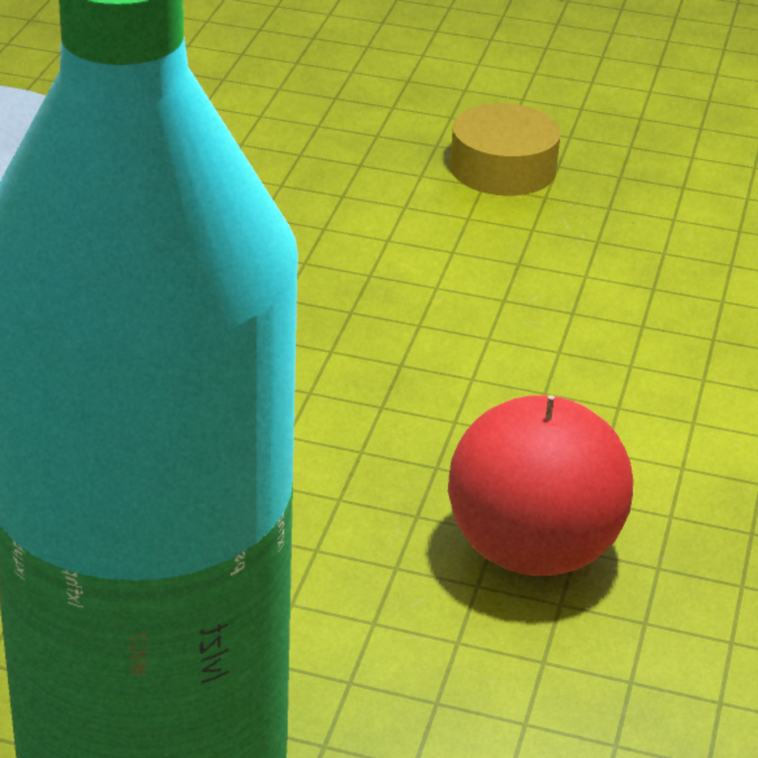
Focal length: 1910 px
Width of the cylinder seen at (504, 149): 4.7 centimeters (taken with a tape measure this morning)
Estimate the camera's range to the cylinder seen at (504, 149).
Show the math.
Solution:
Physical span = 4.7 cm (given)
Endpoints: (452, 145), (557, 153)
Span in the image = √((557 - 452)² + (153 - 145)²) = 105 px
Depth = focal length · physical span / span in the image = 1910 · 4.7 / 105 = 85.5 cm
